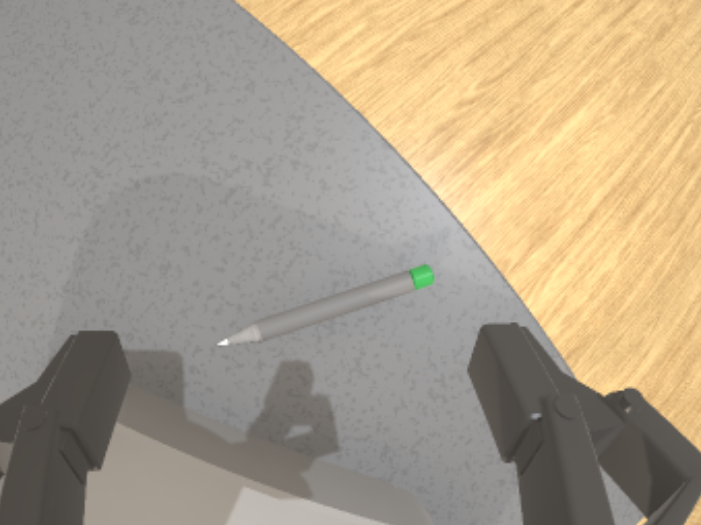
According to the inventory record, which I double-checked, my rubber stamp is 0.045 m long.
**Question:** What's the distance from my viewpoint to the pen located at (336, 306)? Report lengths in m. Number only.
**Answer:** 0.174

